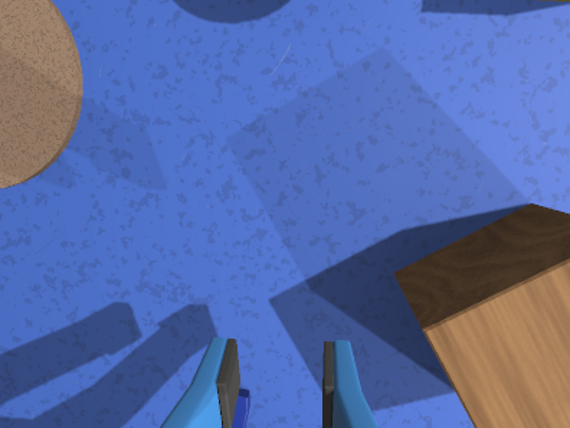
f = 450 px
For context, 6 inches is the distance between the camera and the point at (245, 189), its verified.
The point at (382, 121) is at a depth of 6 inches.
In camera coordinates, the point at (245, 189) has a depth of 6 inches.
